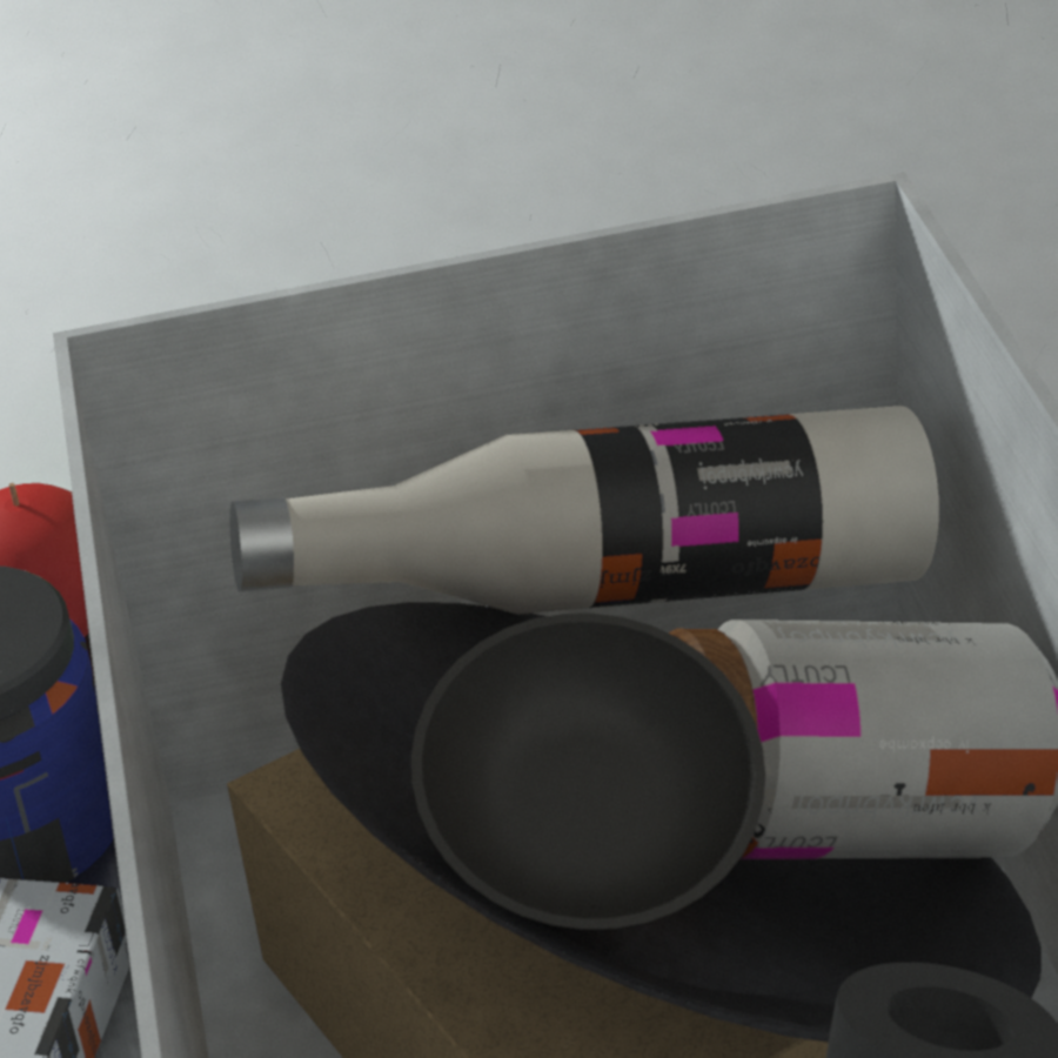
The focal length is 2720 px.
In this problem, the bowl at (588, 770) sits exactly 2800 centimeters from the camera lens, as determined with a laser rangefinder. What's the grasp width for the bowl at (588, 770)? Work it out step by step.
2800 centimeters can't be right, so I'll go by the picture.
Distance: about 77.6 cm
Edges: (412, 770), (764, 770)
Apparent size = 764 - 412 = 352 px
Physical size = distance * apparent size / focal length = 77.6 * 352 / 2720 = 10.0 cm
